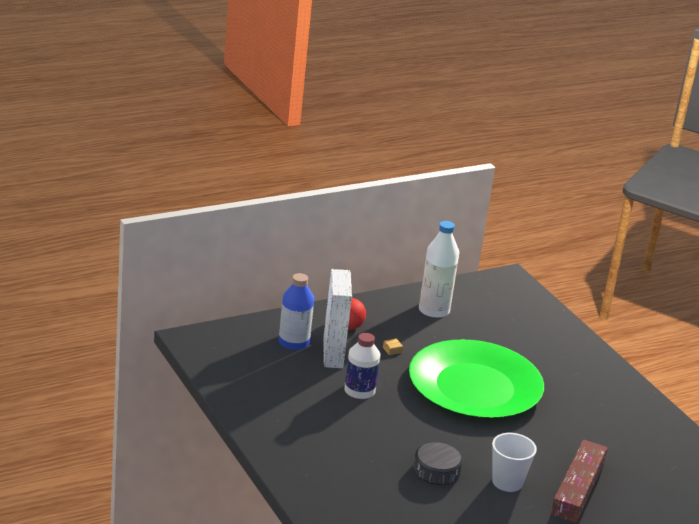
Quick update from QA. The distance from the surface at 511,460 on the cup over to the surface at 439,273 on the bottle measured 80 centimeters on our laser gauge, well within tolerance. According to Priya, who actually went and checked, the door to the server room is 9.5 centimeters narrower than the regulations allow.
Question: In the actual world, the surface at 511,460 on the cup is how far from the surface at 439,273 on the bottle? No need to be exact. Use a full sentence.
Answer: As the crow flies, the surface at 511,460 on the cup to the surface at 439,273 on the bottle is 80 centimeters.

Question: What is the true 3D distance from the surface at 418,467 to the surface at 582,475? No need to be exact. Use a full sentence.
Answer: Measured point to point, the surface at 418,467 and the surface at 582,475 are 40 centimeters apart.

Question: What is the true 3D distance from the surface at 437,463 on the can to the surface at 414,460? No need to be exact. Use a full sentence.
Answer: Between the surface at 437,463 on the can and the surface at 414,460, the distance is 6 centimeters.

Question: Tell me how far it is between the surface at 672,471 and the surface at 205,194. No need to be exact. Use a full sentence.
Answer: From the surface at 672,471 to the surface at 205,194 it is 381 centimeters.

